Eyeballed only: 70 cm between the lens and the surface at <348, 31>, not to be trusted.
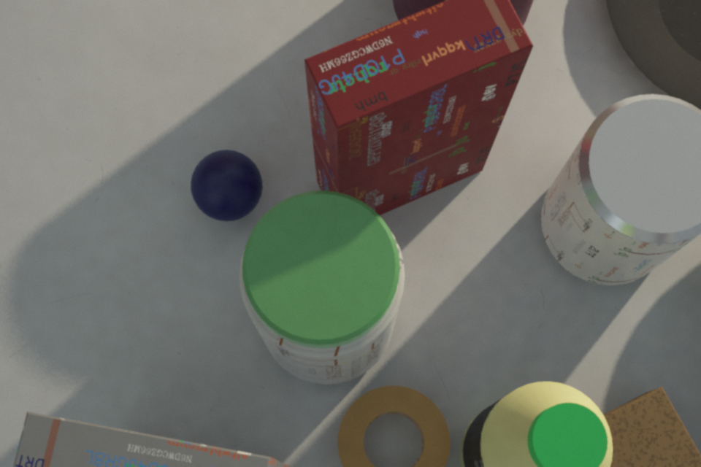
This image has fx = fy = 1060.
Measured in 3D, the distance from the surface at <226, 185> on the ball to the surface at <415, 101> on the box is 16.1 cm.
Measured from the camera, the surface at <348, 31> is 63.5 cm away.
